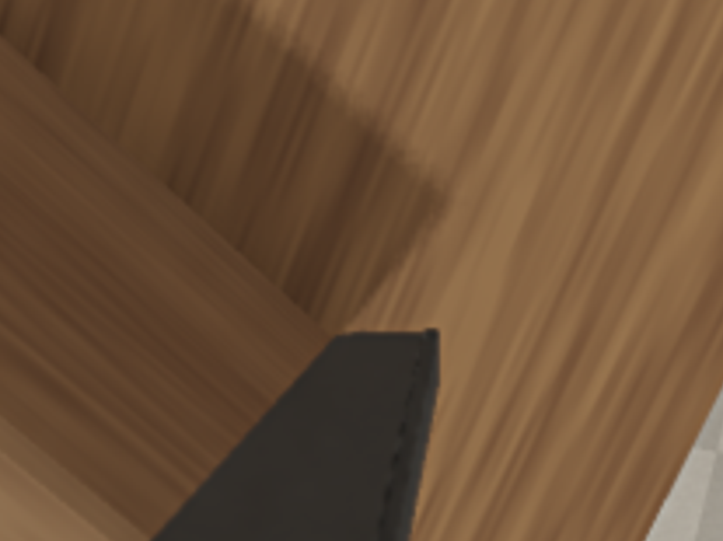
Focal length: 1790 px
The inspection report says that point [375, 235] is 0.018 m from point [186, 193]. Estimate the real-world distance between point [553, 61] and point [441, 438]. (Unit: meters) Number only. 0.041
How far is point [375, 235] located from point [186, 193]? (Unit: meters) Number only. 0.018
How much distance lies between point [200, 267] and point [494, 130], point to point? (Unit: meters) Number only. 0.029
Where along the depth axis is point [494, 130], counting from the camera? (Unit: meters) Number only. 0.166
